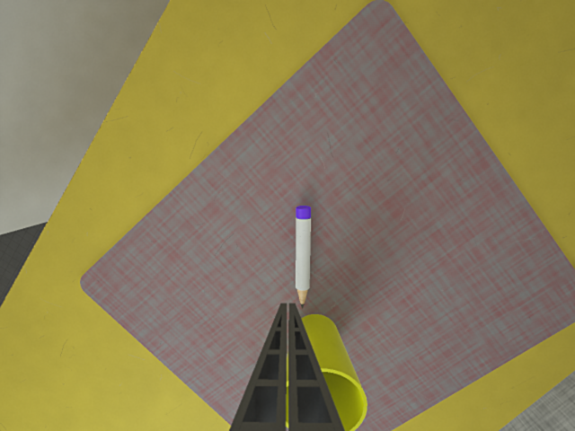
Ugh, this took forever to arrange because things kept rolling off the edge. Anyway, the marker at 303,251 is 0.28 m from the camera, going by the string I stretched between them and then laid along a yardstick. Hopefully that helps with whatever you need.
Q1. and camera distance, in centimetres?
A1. 28 cm

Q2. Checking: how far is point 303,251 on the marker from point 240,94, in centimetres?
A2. 16.9 cm

